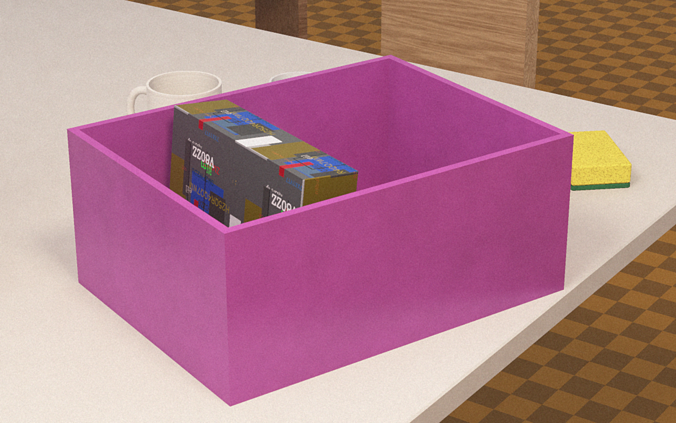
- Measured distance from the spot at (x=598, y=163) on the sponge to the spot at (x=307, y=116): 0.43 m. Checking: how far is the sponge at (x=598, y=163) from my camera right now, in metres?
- Depth: 2.19 m.
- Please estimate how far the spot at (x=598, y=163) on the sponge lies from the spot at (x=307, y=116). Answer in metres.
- No need to estimate: it's 0.43 m.
